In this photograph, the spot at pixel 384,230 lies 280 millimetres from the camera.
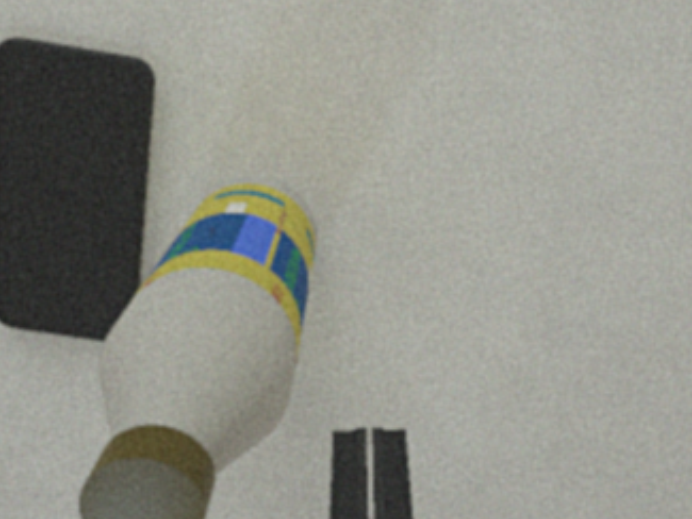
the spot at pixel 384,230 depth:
280 millimetres
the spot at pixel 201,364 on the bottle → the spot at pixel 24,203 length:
149 millimetres
